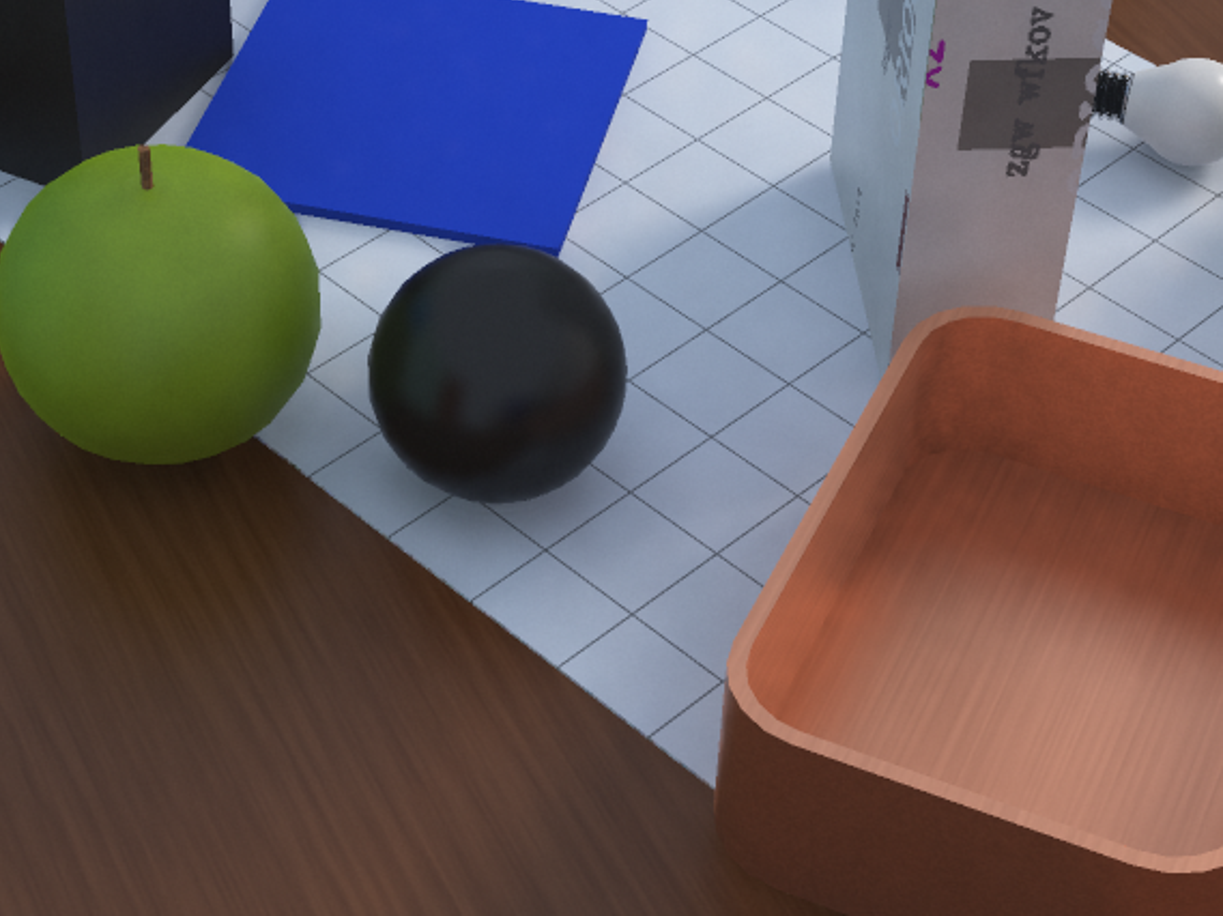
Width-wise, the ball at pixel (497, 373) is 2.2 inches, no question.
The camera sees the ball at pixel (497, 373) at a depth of 23.7 inches.
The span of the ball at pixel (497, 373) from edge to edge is 2.2 inches.
